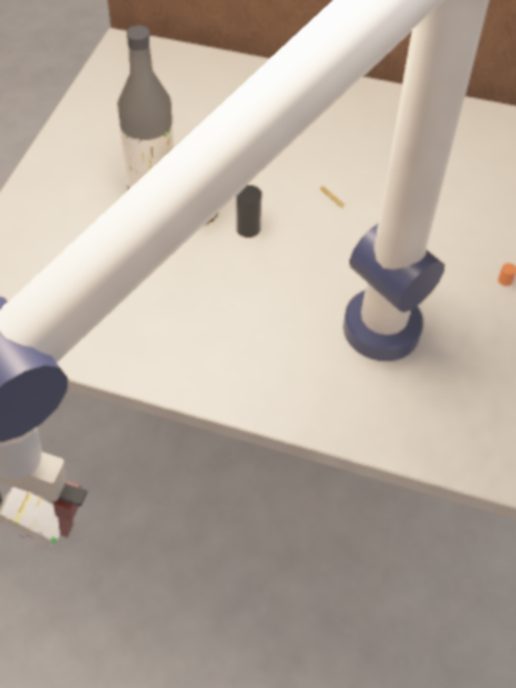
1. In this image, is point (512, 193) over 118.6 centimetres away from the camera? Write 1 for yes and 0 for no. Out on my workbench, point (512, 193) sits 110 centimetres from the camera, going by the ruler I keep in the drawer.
0
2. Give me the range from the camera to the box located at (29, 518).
71.6 centimetres
